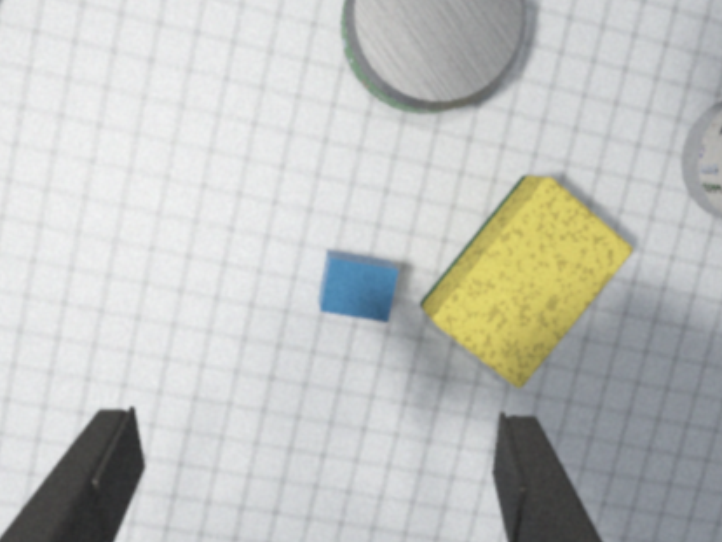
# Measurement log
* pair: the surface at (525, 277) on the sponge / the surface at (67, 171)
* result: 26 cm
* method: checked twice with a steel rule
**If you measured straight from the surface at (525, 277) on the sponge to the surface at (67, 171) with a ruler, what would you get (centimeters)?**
26 cm

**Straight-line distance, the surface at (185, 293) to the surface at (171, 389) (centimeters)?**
5.8 cm

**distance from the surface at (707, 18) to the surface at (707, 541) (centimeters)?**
33.8 cm

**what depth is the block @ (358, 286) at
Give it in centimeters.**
35.1 cm

